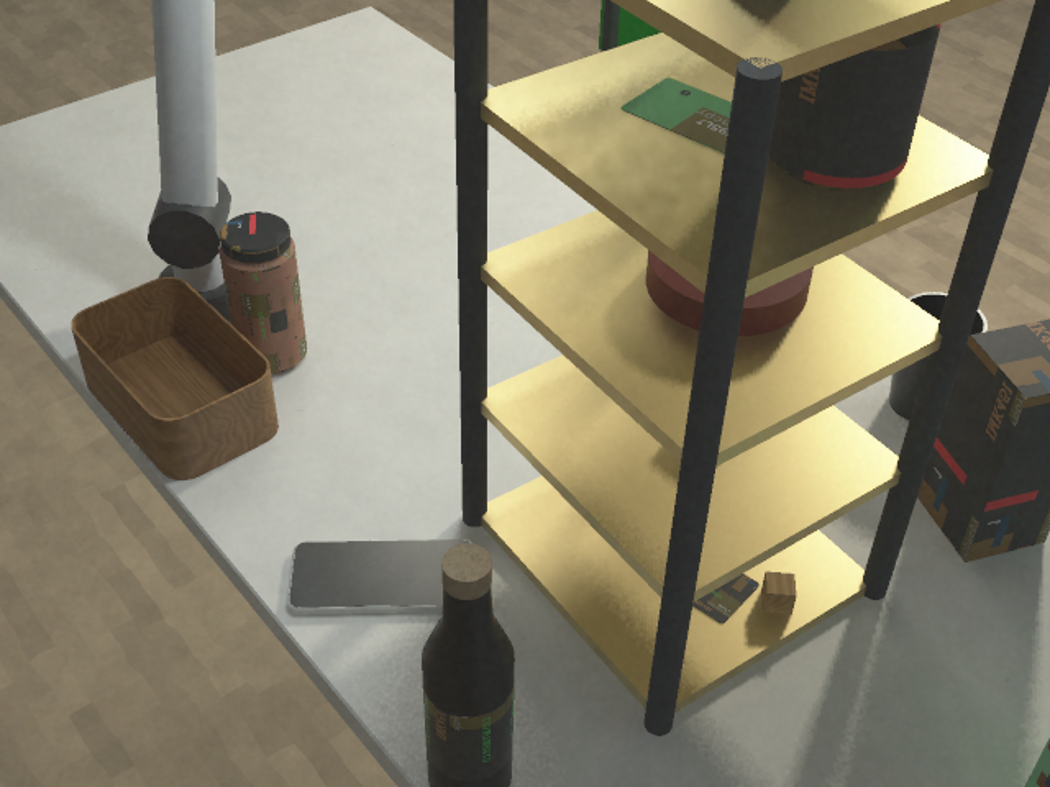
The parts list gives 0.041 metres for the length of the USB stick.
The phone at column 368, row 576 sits 1.058 metres from the camera.
